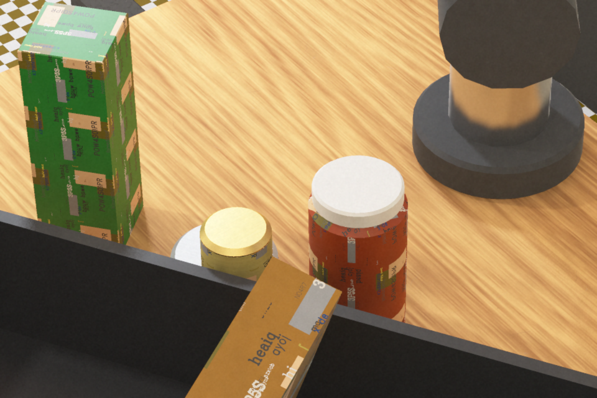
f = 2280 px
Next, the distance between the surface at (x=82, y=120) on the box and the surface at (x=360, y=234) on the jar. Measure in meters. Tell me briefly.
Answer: ~0.25 m
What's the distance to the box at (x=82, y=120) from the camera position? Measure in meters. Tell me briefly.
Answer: Maybe 1.75 m.
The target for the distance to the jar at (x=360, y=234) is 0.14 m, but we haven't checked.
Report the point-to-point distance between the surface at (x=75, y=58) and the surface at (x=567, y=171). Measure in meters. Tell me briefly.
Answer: Somewhere around 0.44 m.
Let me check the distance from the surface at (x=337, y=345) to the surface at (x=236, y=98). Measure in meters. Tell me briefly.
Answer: Close to 0.41 m.
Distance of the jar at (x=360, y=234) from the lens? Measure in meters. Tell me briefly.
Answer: The jar at (x=360, y=234) sits about 1.66 m away.
